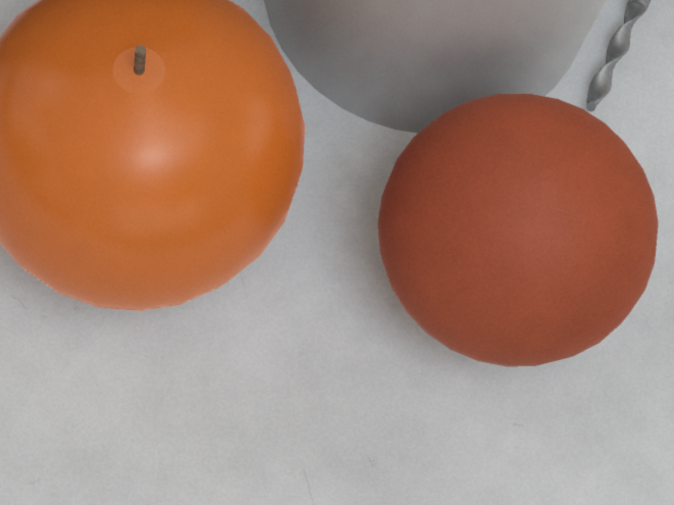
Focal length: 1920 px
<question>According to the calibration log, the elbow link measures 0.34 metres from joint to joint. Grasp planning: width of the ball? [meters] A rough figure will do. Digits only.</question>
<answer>0.06</answer>
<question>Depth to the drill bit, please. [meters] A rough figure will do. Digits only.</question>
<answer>0.53</answer>
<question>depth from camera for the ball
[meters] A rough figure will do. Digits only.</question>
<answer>0.44</answer>
